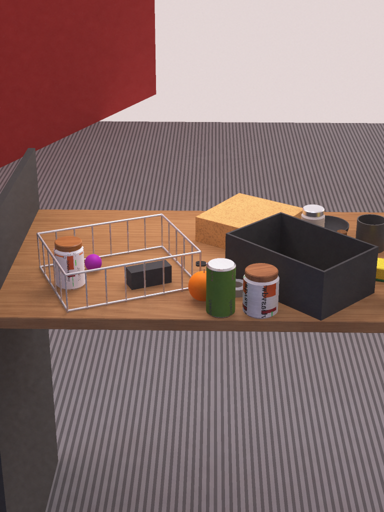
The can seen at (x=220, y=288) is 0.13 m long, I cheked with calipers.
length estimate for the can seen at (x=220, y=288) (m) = 0.13
